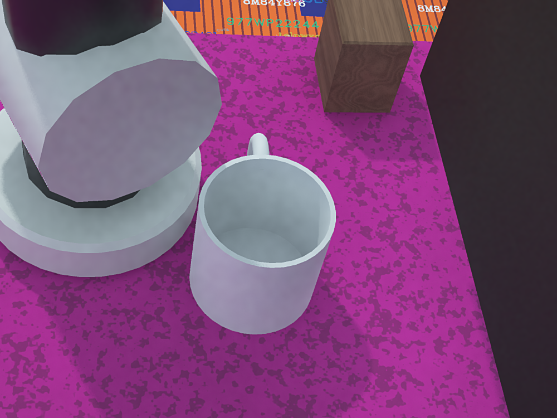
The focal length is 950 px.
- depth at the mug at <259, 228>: 61.8 cm
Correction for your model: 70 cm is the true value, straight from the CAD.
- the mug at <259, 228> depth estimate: 70 cm
